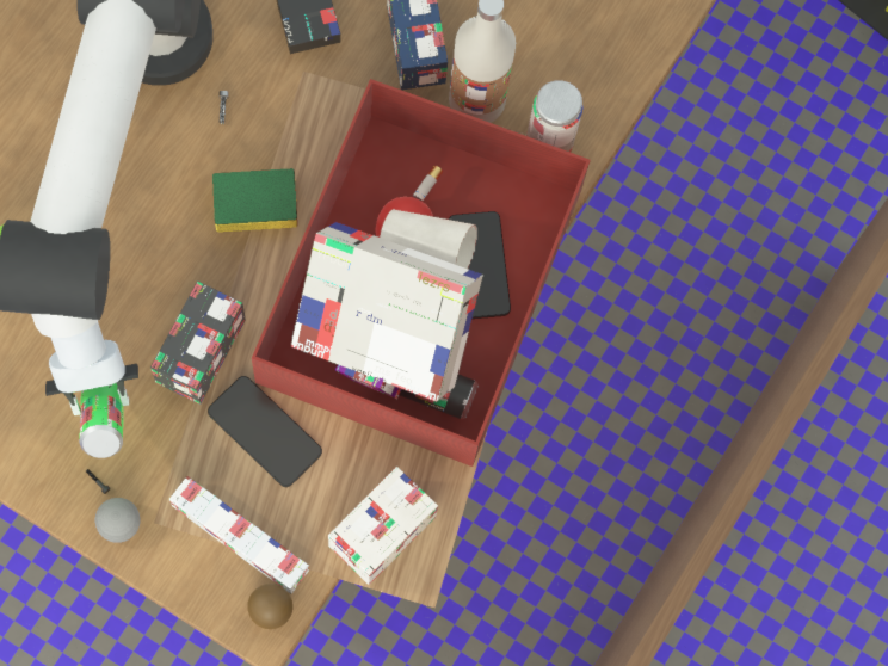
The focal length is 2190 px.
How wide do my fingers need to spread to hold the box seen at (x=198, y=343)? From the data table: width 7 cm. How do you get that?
Real size = 7.0 cm (given)
No estimate is needed, so the answer is 7.0 cm.
